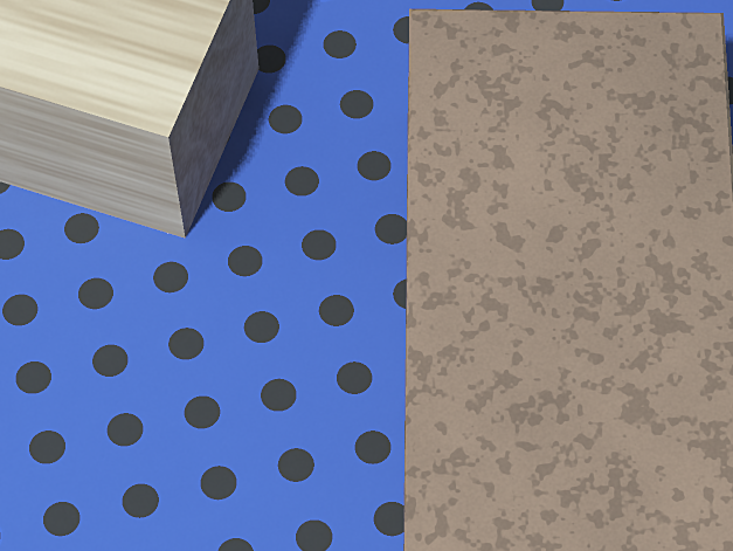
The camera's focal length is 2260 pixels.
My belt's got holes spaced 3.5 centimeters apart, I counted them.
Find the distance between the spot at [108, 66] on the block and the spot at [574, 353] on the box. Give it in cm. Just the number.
12.2
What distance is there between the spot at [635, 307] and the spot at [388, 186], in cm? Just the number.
8.7
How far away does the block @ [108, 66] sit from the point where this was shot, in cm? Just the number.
49.9
